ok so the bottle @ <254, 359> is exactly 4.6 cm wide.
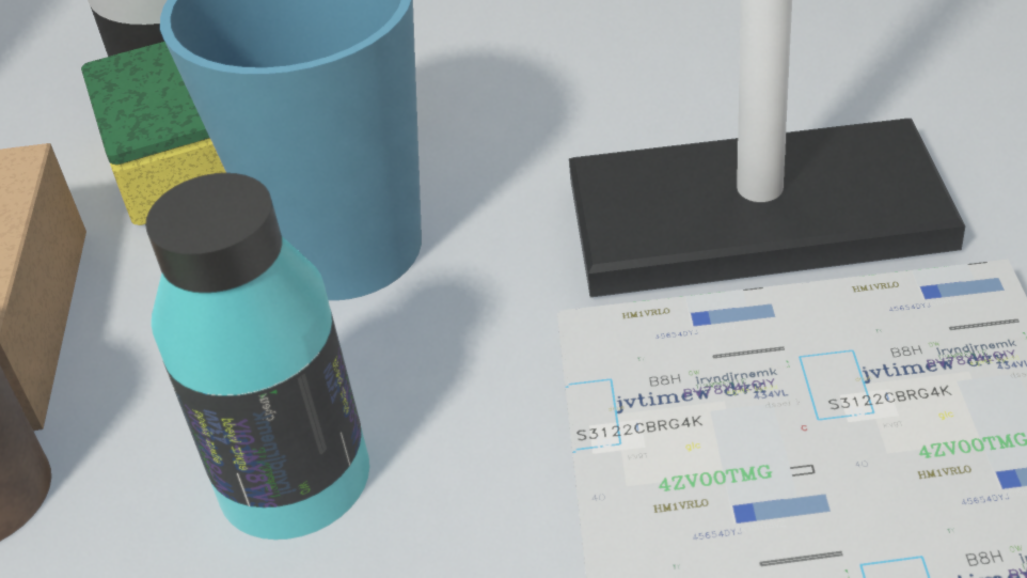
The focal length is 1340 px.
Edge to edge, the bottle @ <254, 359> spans 4.6 cm.
